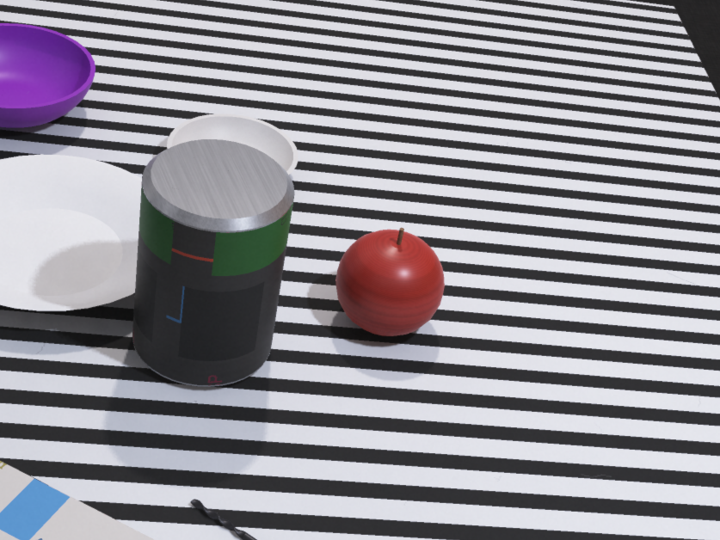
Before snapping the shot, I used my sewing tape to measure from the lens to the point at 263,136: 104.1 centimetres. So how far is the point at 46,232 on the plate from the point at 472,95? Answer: I get 43.5 centimetres.
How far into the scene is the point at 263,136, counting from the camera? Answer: That's 104.1 centimetres.
